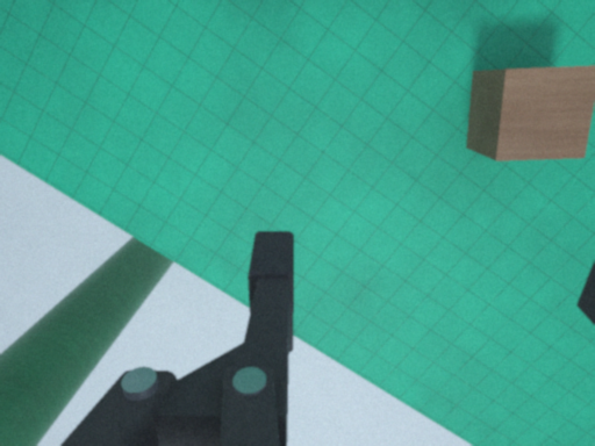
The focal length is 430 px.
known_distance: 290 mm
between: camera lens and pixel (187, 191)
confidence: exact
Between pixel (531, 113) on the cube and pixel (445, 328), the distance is 165 mm.
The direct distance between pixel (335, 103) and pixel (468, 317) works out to 182 mm.
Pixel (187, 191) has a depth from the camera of 290 mm.
